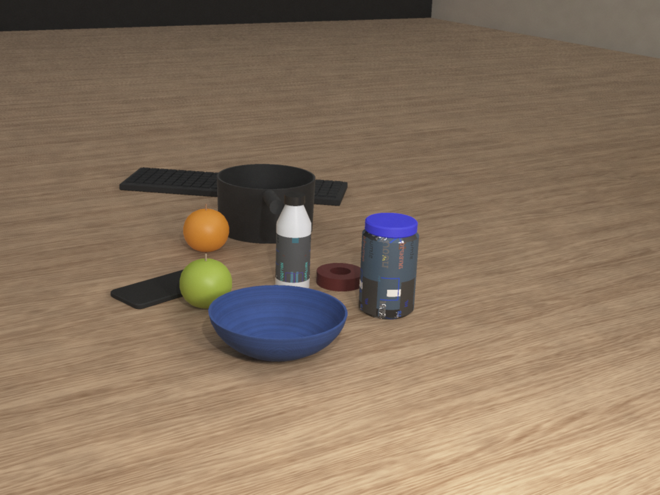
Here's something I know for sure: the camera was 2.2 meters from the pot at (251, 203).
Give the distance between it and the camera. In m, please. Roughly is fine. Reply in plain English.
According to the information above, 2.2 meters.

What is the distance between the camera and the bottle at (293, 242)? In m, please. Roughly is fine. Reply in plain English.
Depth: 1.9 meters.

